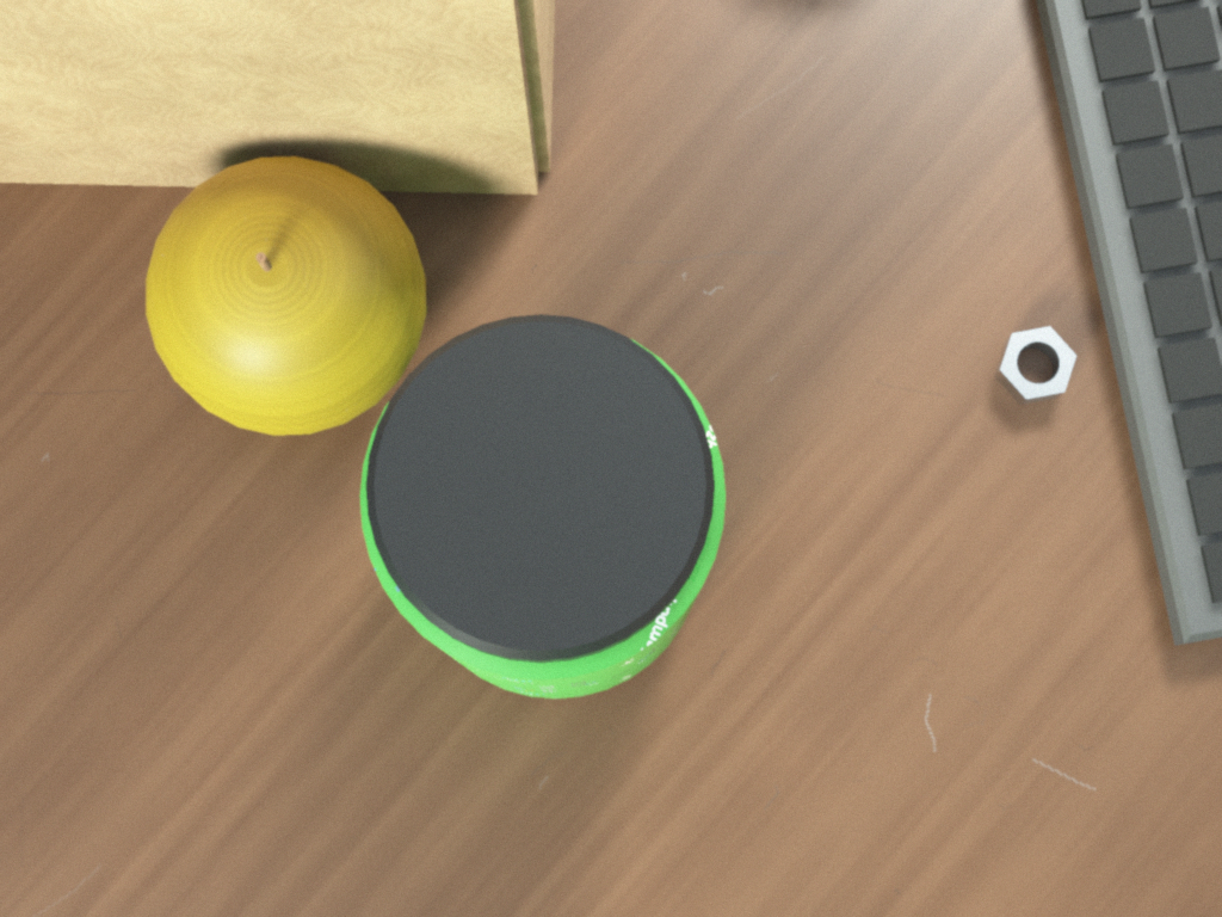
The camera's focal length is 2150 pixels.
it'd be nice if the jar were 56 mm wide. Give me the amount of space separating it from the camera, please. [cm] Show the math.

True span ~ 8.0 cm
Edges: (380, 420), (703, 582)
Apparent span = sqrt((703 - 380)**2 + (582 - 420)**2) = 361 px
Distance from the camera = focal length * true span / apparent span = 2150 * 8.0 / 361 = 47.6 cm
